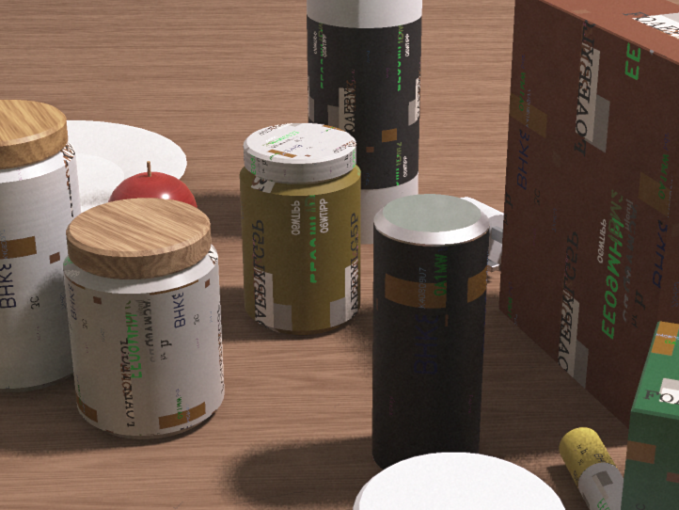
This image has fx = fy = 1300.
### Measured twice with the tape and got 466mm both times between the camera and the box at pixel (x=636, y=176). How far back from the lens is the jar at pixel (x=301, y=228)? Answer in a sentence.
The jar at pixel (x=301, y=228) sits 544mm from the camera.

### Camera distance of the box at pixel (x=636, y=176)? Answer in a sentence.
The distance between the lens and the box at pixel (x=636, y=176) is 466mm.

